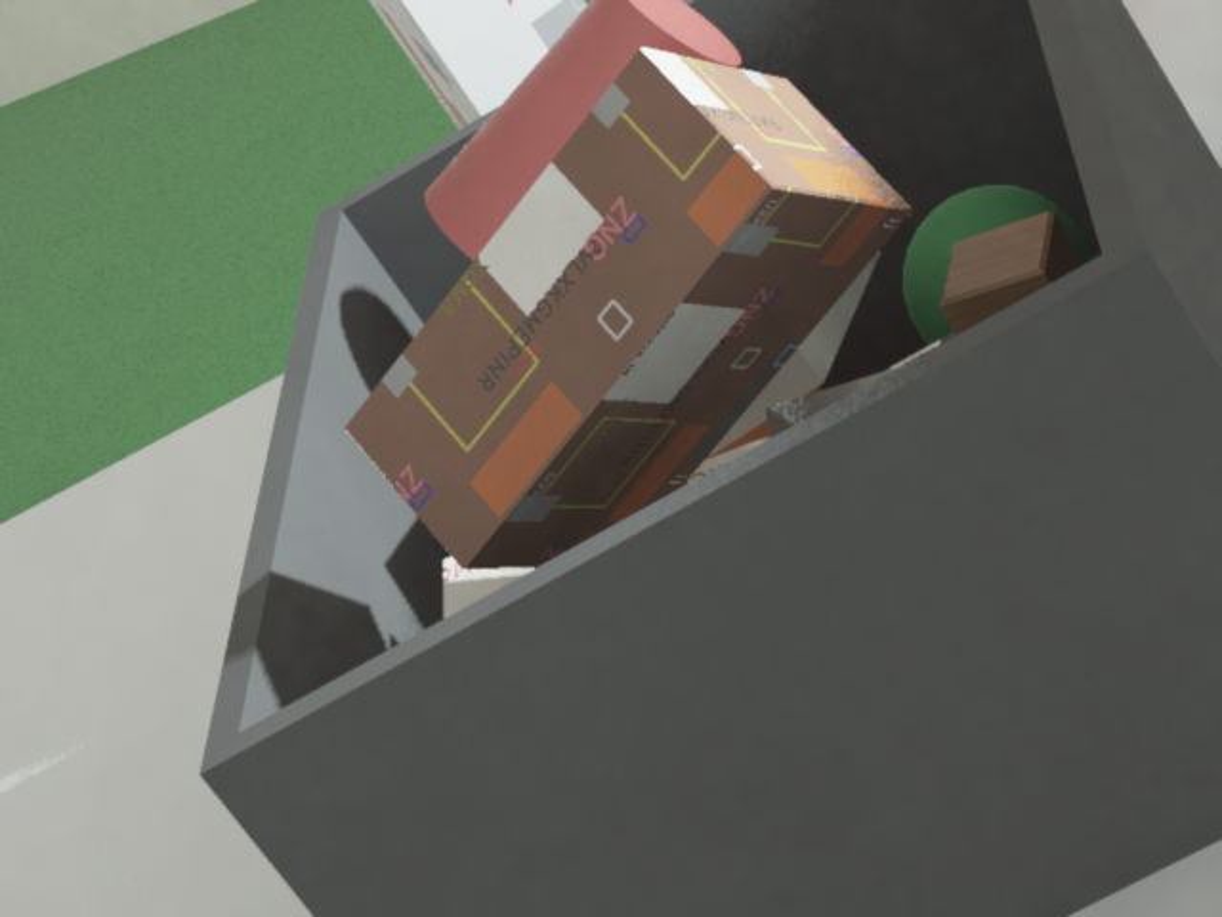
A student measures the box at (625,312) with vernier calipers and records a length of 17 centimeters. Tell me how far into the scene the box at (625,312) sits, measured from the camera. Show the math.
Actual size ≈ 17.0 cm (your figure)
Opposite edges: (435, 538), (803, 96)
Size in the image = √((803 − 435)² + (538 − 96)²) = 575 px
Focal length ≈ 3490 px
Depth = focal length × actual size / size in the image = 3490 × 17.0 / 575 = 103.2 cm
